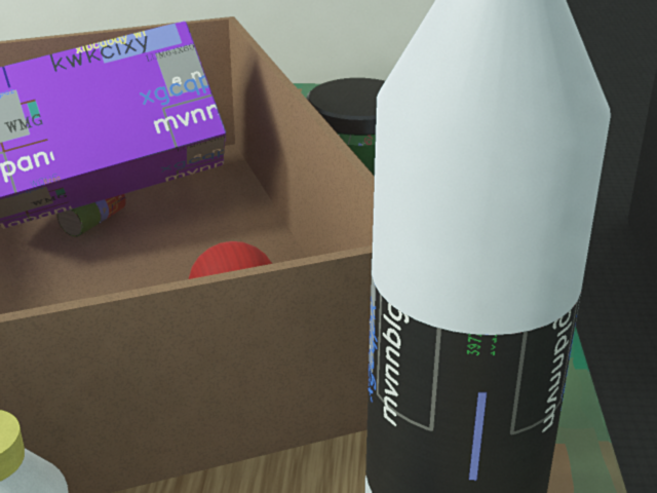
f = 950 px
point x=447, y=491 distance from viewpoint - 41.1 cm
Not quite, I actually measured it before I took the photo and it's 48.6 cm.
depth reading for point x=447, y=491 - 48.6 cm
